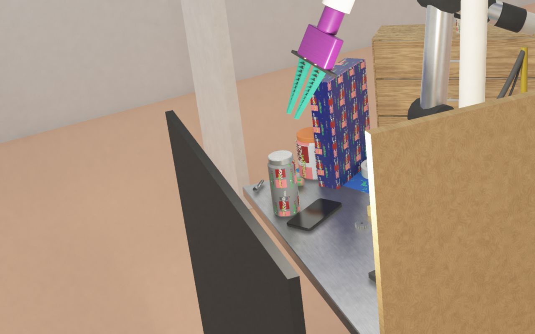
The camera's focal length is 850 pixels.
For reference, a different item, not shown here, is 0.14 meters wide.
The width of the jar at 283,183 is 0.06 meters.
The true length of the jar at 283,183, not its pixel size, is 0.16 meters.
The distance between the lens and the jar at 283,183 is 2.01 meters.
